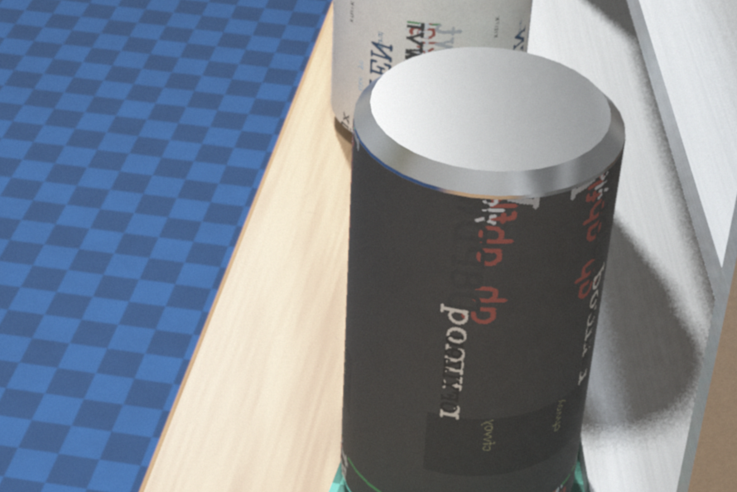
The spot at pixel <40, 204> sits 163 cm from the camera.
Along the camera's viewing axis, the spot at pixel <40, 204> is 163 cm out.
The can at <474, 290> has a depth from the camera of 32 cm.
